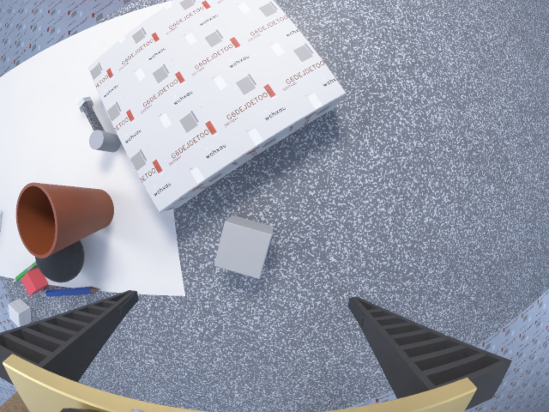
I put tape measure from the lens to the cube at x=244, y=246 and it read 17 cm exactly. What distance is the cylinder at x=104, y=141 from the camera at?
About 17 cm

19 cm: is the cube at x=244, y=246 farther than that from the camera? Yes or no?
No

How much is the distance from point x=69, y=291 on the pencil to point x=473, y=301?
About 41 cm

